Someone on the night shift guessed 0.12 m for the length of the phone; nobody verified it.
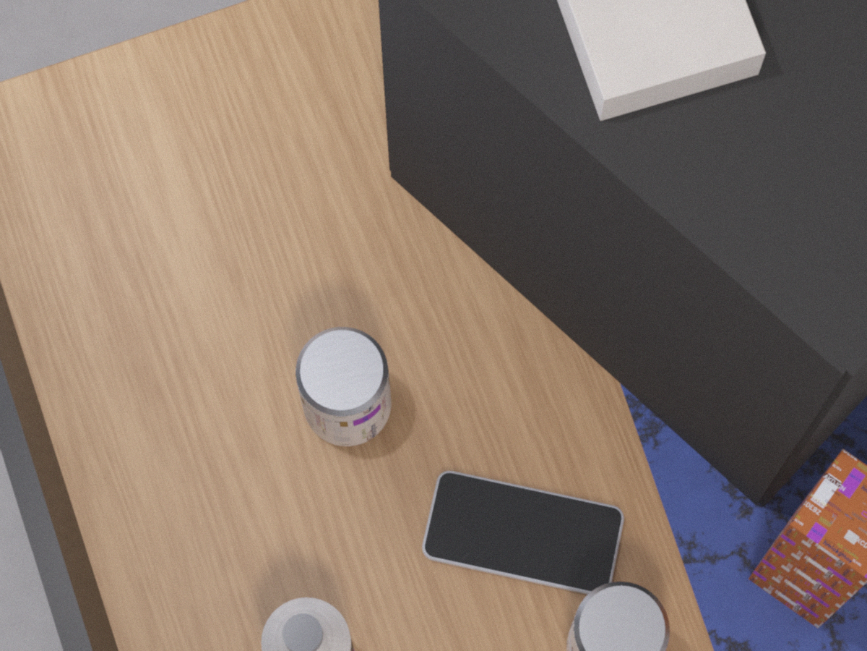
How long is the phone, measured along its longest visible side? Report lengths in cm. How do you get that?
Distance from the camera: about 180.6 cm
Edge pixels: (429, 513), (616, 553)
Size in the image = sqrt((616 - 429)^2 + (553 - 513)^2) = 191 px
Focal length: about 2190 px
True size = distance from the camera * size in the image / focal length = 180.6 * 191 / 2190 = 15.8 cm
